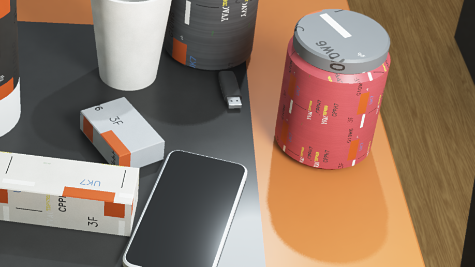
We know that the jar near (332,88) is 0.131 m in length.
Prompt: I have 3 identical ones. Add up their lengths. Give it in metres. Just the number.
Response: 0.393

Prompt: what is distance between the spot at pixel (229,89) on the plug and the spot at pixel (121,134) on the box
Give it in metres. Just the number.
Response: 0.127

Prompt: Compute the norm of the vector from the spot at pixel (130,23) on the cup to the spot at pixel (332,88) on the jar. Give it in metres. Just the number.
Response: 0.183

